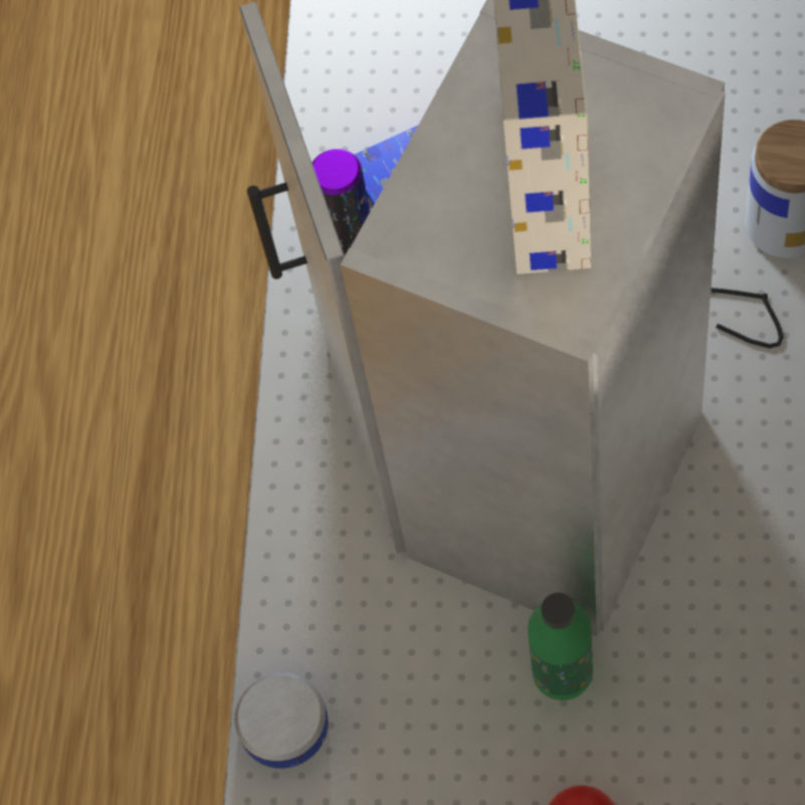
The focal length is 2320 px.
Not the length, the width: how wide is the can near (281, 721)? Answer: approx. 0.08 metres
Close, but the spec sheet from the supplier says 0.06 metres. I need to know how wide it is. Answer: 0.06 metres
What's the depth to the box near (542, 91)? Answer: approx. 1.09 metres
